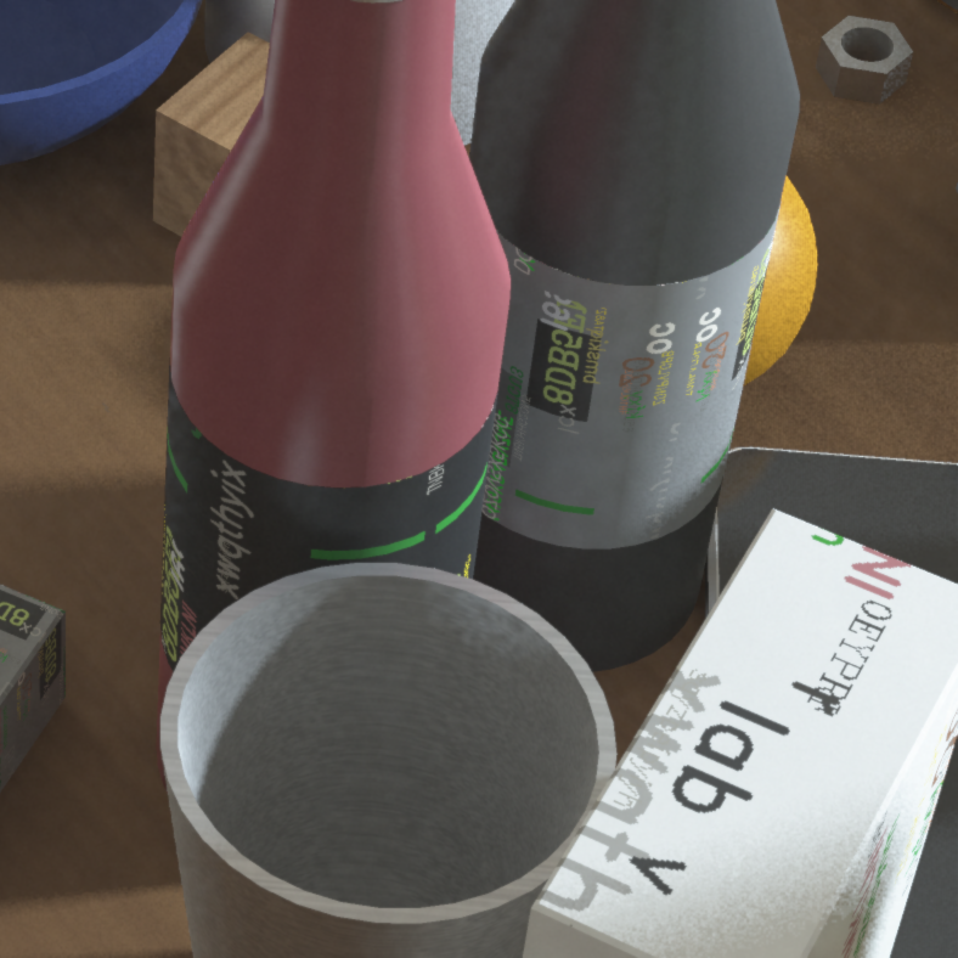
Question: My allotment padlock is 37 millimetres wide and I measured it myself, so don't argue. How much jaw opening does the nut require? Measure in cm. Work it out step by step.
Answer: Depth: about 87.3 cm
Edges: (818, 52), (908, 67)
Size in the image = sqrt((908 - 818)^2 + (67 - 52)^2) = 91 px
Focal length: about 3590 px
Physical size = depth * size in the image / focal length = 87.3 * 91 / 3590 = 2.2 cm
